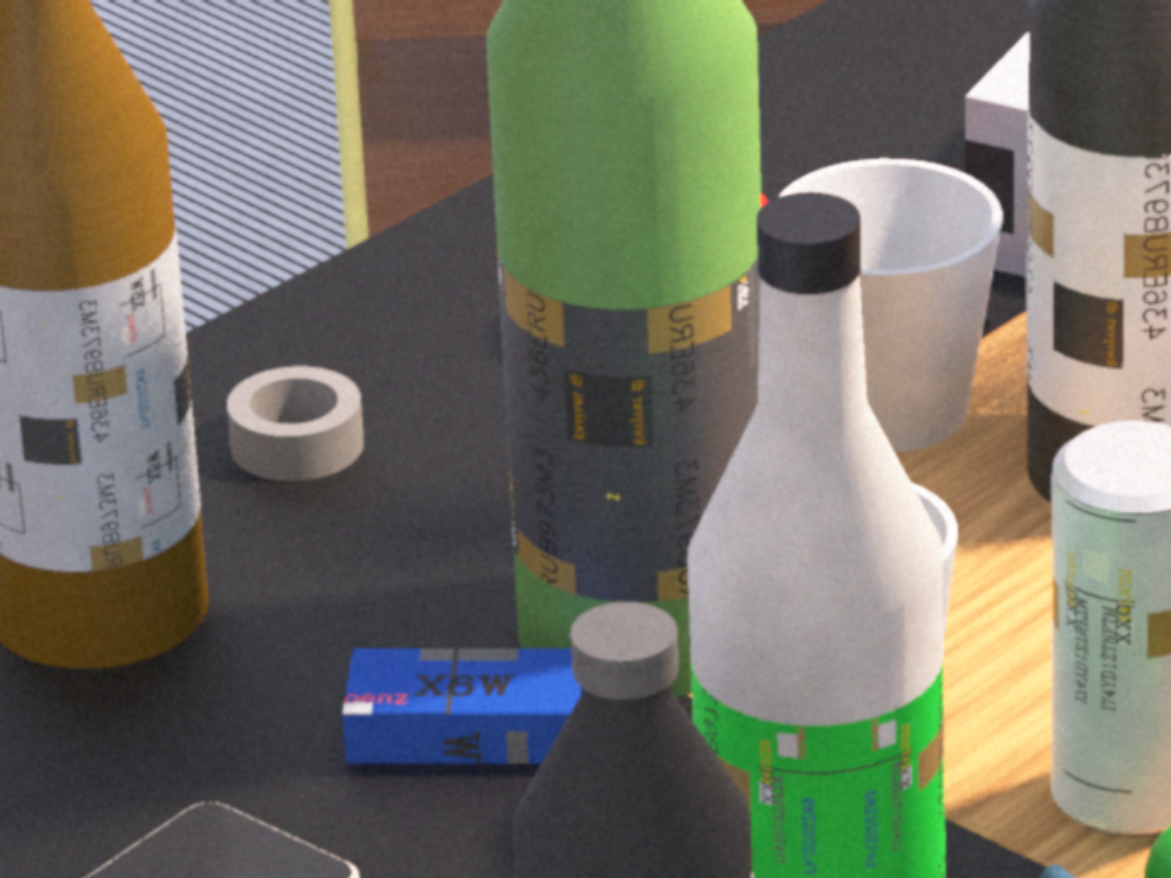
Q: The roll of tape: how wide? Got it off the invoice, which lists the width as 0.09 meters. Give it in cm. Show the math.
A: Real span ≈ 9.0 cm (from the question)
There's nothing to calculate: the width is 9.0 cm.
